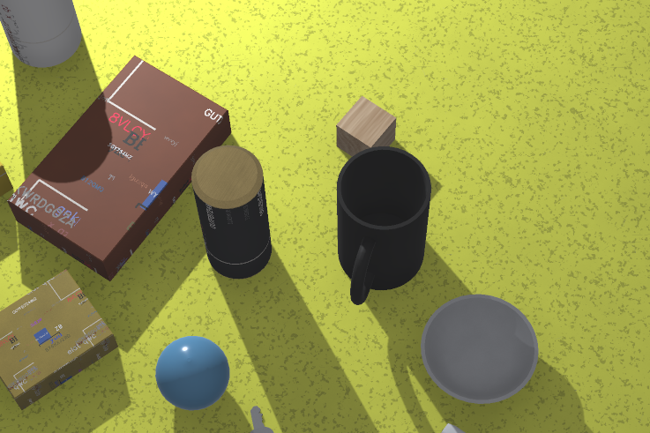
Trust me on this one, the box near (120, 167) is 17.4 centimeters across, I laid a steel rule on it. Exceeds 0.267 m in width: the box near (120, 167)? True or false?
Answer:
False
